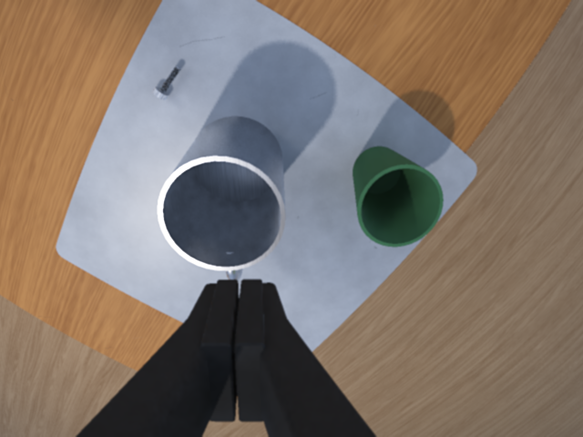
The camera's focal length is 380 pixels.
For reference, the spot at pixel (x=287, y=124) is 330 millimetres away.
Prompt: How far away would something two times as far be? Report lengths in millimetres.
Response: 660 millimetres

